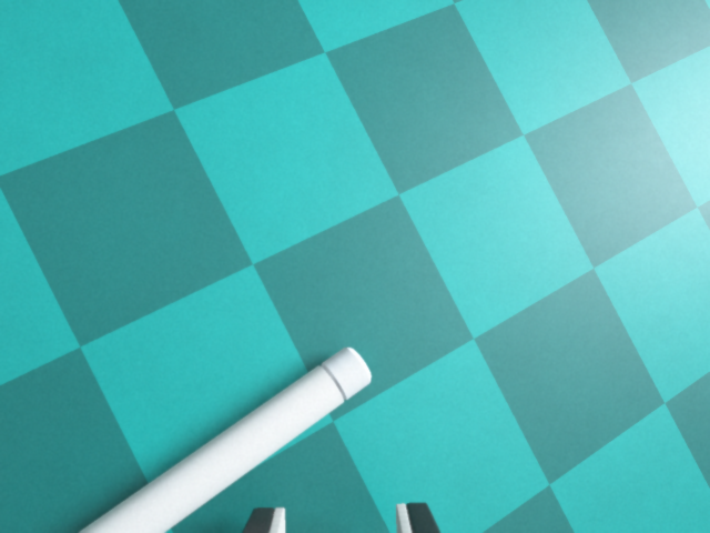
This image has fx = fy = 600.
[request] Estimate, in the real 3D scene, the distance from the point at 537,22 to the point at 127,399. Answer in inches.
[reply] Approx. 6.5 inches
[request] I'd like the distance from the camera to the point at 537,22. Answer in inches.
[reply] Approx. 7.5 inches
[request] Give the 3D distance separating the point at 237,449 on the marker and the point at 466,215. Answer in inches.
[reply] Approx. 3.5 inches
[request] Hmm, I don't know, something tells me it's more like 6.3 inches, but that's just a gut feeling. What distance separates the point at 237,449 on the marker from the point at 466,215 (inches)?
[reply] Approx. 3.5 inches
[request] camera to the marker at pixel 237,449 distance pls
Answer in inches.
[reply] Approx. 5.4 inches
